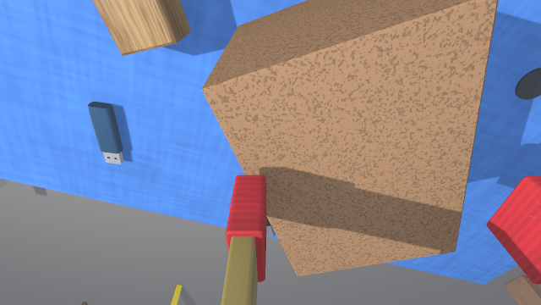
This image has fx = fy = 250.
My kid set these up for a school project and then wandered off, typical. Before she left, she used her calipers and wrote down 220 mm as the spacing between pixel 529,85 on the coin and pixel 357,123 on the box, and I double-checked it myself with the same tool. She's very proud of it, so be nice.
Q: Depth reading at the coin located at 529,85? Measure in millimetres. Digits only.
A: 213
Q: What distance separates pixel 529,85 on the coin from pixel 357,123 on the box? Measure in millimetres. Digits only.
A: 220
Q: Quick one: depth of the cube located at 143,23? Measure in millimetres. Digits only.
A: 156
